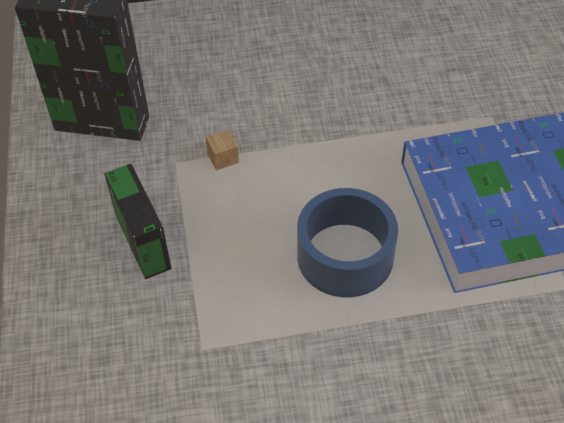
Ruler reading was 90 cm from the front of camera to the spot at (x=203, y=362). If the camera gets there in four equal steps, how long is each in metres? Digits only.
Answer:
0.225
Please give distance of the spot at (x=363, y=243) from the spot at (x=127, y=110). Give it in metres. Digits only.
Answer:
0.321
